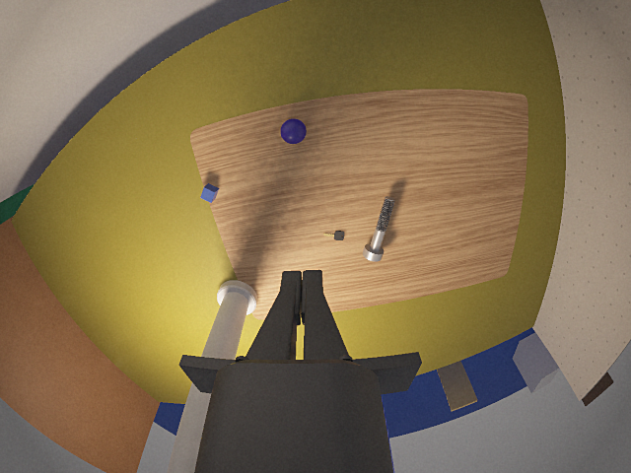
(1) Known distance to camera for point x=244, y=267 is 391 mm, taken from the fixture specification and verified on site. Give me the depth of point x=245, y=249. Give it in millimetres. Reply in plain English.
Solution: It's 376 mm away.
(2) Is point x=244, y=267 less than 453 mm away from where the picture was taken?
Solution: Yes.
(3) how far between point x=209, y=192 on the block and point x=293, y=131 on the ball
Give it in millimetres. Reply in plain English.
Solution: I get 136 mm.
